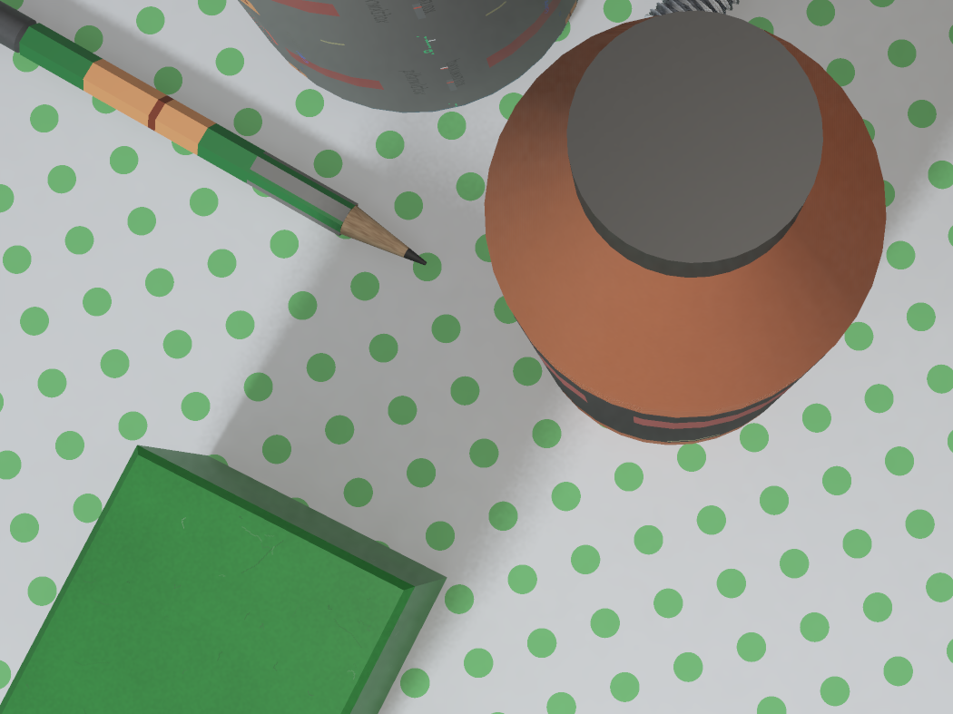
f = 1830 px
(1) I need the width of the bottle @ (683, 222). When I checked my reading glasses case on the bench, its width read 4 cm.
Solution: 5.7 cm.
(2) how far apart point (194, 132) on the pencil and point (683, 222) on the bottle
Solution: 19.5 cm.
